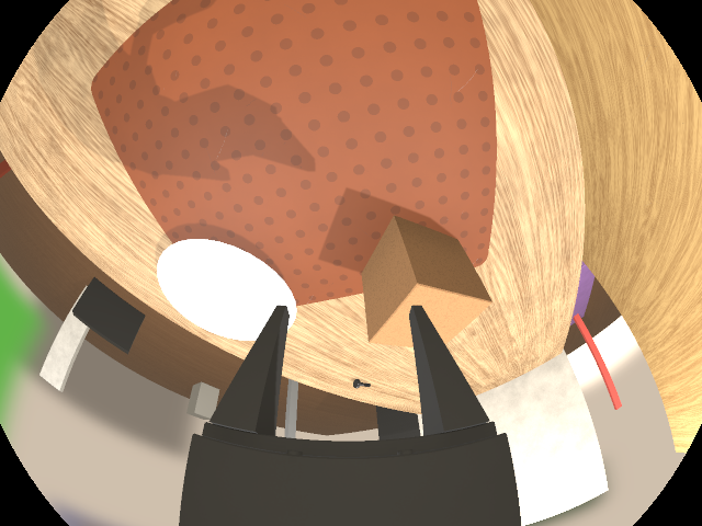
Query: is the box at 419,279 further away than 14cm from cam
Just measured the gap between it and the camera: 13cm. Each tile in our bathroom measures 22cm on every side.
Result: Nope
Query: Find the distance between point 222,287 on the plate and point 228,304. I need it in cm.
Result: 3
